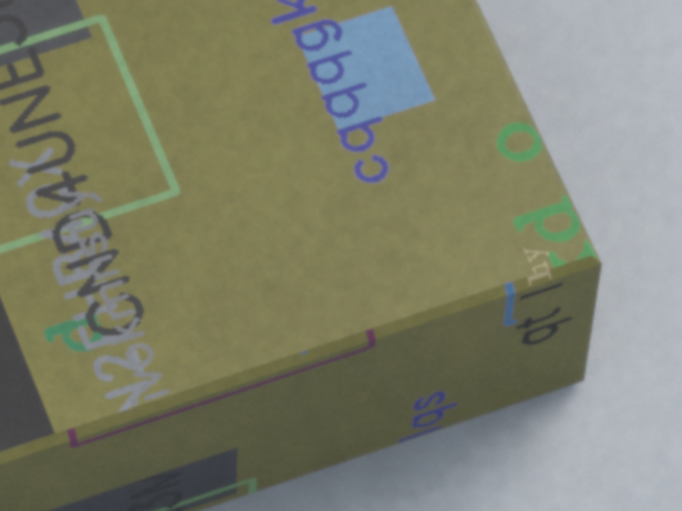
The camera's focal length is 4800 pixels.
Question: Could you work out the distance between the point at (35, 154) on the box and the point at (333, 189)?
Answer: 2.8cm

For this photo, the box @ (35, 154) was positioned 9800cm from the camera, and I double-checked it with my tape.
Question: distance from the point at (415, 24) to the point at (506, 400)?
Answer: 3.8cm

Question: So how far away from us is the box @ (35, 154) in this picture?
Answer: I think there's been a mix-up: it looks like 45cm, not 9800cm.

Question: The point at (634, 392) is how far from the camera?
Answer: 46.9cm

